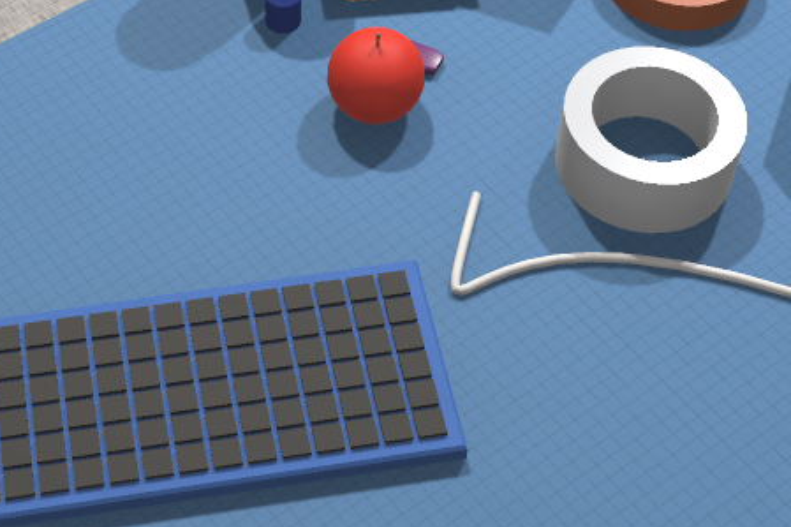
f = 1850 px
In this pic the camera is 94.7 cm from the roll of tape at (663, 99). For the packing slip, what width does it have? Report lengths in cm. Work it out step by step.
Depth = 94.7 cm (as stated)
Edges: (563, 118), (737, 161)
Apparent size = sqrt((737 - 563)**2 + (161 - 118)**2) = 179 px
Physical size = depth * apparent size / focal length = 94.7 * 179 / 1850 = 9.2 cm
